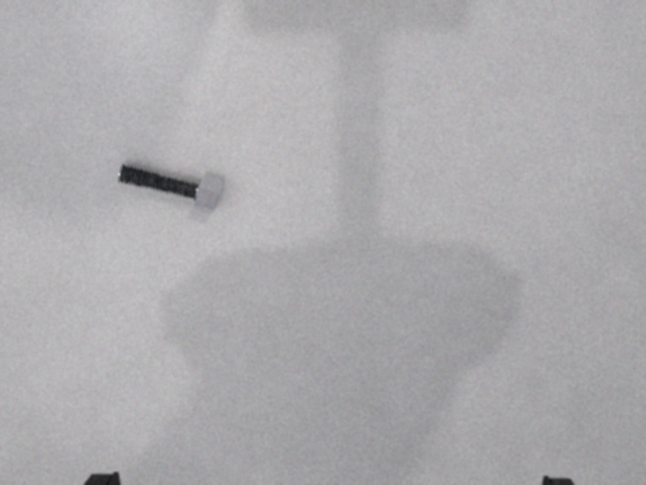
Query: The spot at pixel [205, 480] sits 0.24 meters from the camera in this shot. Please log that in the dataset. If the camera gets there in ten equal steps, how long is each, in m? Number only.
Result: 0.024
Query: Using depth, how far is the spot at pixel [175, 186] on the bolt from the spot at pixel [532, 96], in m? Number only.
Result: 0.119
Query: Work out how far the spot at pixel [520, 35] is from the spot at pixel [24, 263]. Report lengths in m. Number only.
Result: 0.174
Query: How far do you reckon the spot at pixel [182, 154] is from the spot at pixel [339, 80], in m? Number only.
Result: 0.054
